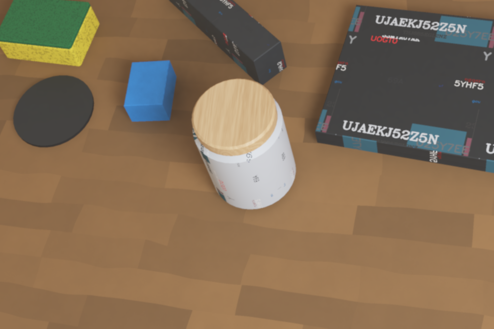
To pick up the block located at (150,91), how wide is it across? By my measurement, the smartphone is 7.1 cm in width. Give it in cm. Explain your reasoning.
Distance ≈ 95.0 cm
Edges: (127, 87), (173, 94)
Apparent span = sqrt((173 - 127)^2 + (94 - 87)^2) = 47 px
Focal length ≈ 860 px
Physical span = distance * apparent span / focal length = 95.0 * 47 / 860 = 5.2 cm
